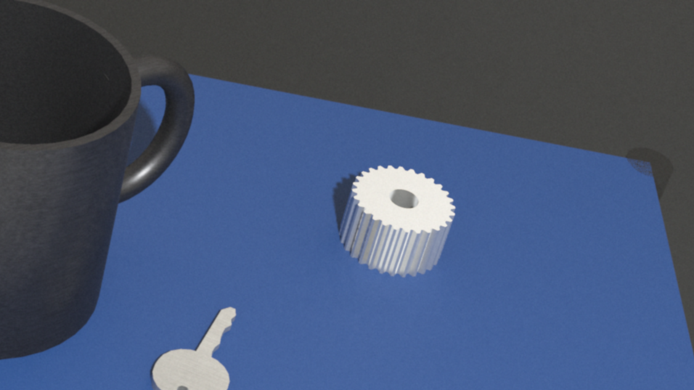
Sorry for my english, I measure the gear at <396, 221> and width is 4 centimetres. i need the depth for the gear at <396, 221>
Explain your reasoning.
Physical size = 4.0 cm (given)
Edges: (346, 204), (446, 237)
Size in the image = sqrt((446 - 346)^2 + (237 - 204)^2) = 105 px
Focal length ≈ 1870 px
Depth = focal length * physical size / size in the image = 1870 * 4.0 / 105 = 71.2 cm
